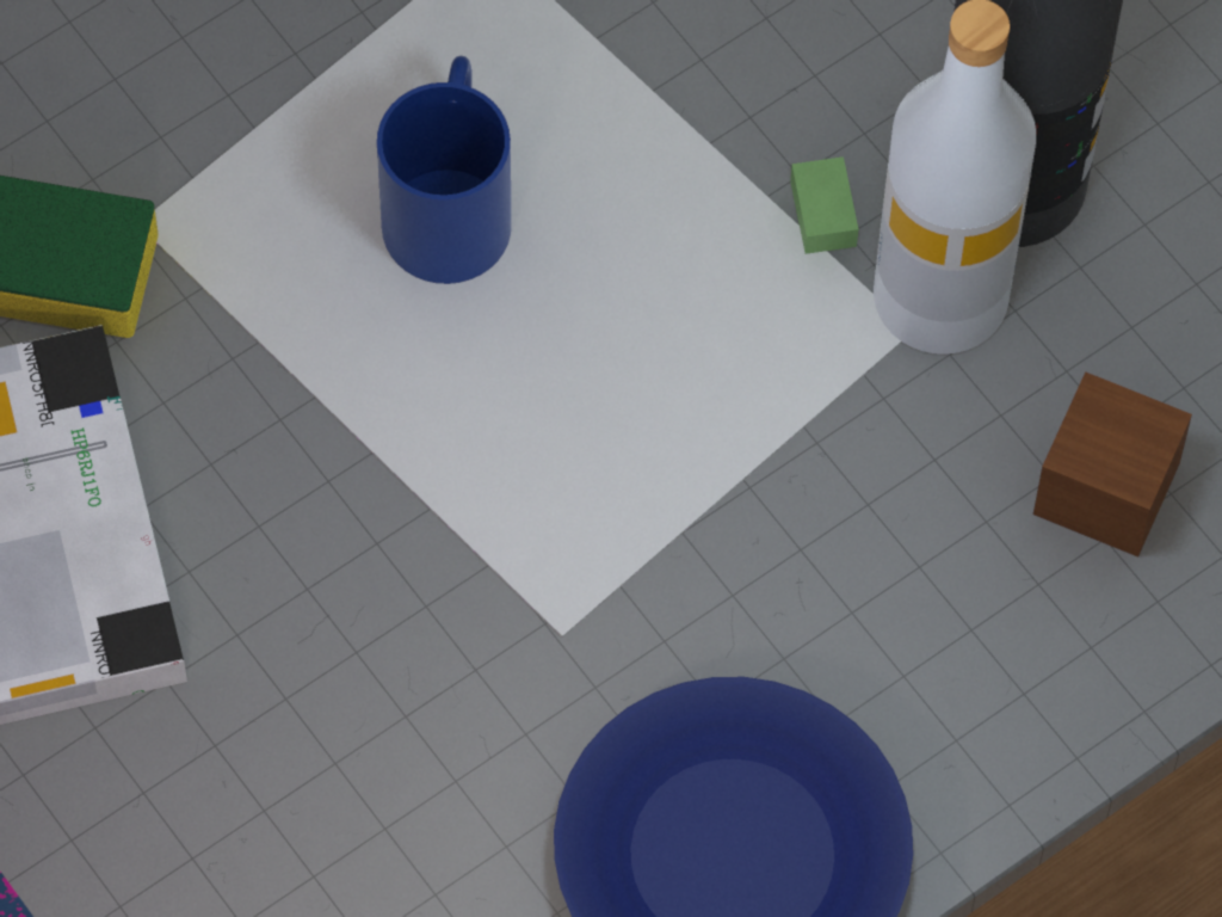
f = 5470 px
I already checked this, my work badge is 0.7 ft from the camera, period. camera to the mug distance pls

10.1 ft

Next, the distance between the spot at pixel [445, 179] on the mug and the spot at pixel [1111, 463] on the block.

1.4 ft

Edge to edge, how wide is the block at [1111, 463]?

0.2 ft

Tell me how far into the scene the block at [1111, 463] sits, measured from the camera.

9.7 ft

